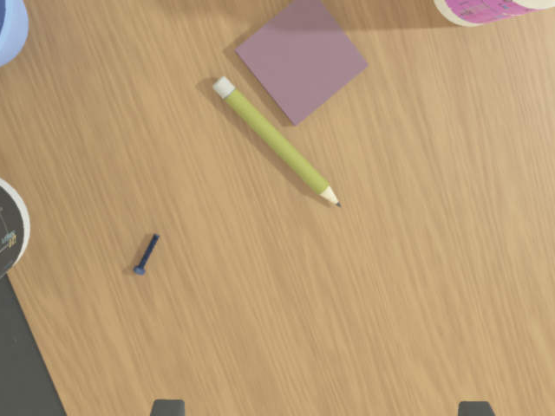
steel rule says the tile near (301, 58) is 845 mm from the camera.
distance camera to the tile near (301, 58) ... 845 mm.
